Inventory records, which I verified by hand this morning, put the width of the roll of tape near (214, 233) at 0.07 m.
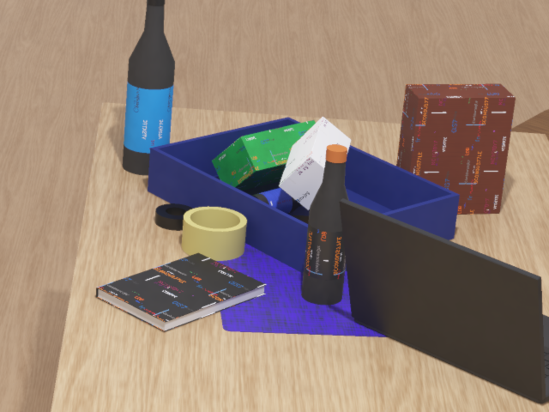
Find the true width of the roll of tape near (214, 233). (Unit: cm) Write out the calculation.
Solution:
True size = 7.0 cm (given)
No estimate is needed, so the answer is 7.0 cm.
